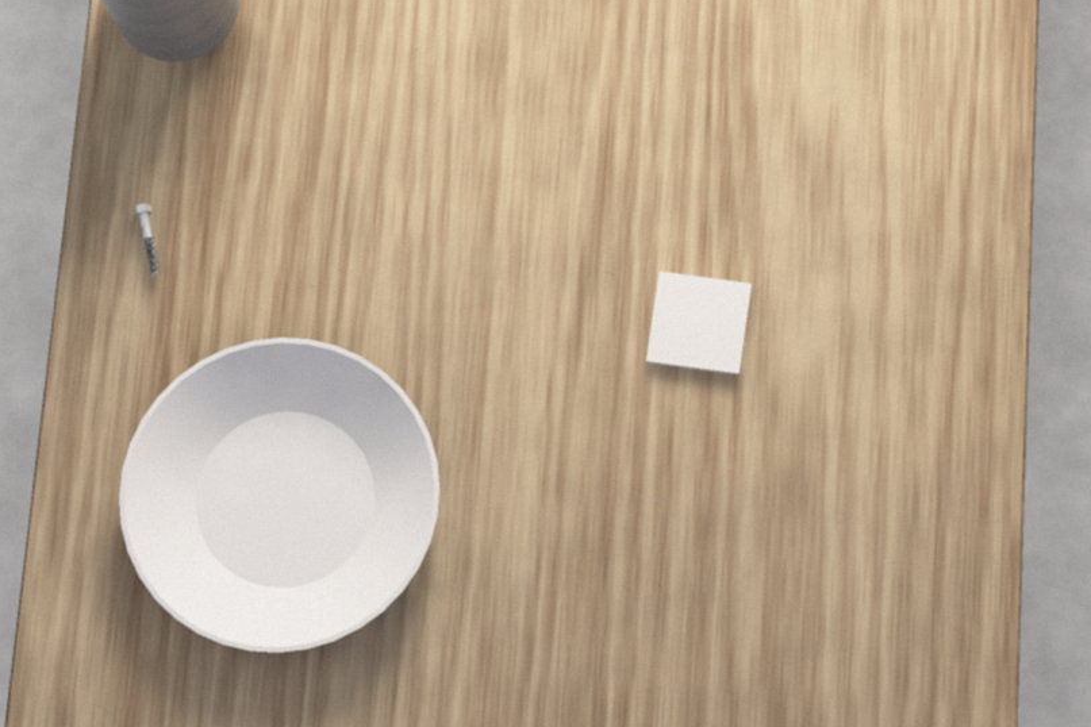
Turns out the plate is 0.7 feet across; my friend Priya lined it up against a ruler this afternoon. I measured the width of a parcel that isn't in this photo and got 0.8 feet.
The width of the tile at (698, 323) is 0.2 feet.
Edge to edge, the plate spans 0.7 feet.
